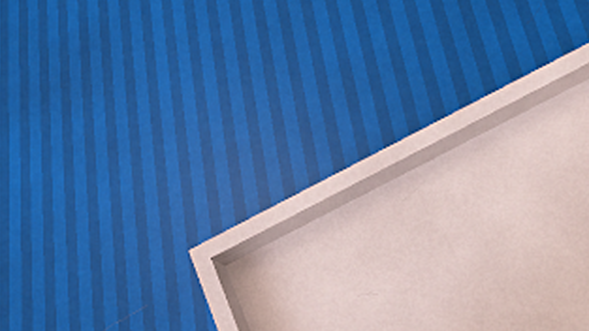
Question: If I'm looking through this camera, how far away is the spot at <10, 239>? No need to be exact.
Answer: About 0.22m.

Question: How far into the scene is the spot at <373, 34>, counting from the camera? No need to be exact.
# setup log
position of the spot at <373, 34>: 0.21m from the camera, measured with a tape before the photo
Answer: 0.21m.

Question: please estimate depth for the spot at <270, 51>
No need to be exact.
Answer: About 0.22m.

